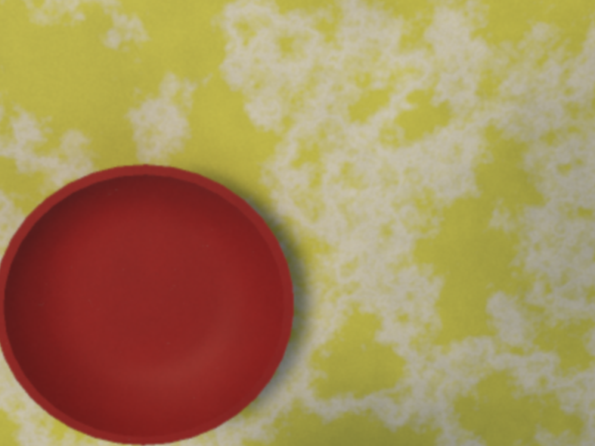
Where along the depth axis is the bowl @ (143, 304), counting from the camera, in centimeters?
28 centimeters.

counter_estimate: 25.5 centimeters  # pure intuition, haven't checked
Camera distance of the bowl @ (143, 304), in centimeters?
28 centimeters.

